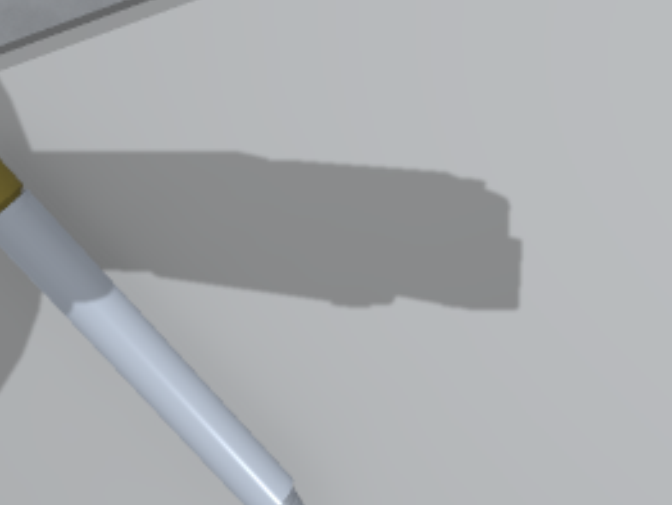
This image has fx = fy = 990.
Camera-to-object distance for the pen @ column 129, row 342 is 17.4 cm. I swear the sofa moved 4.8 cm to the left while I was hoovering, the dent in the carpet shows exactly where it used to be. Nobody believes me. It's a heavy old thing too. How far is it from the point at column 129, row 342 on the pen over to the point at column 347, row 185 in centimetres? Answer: It comes to 4.7 cm.
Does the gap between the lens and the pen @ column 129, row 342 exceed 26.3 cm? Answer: no
